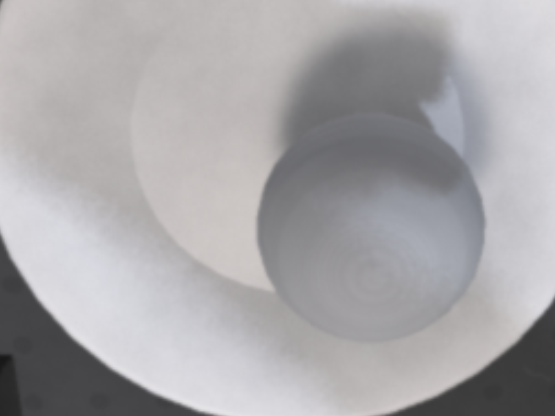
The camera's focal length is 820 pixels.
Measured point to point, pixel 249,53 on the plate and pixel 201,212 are 2.3 inches apart.
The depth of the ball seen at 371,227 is 8.1 inches.
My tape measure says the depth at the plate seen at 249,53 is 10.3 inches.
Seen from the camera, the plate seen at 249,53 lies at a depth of 10.3 inches.
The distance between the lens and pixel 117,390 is 12.5 inches.
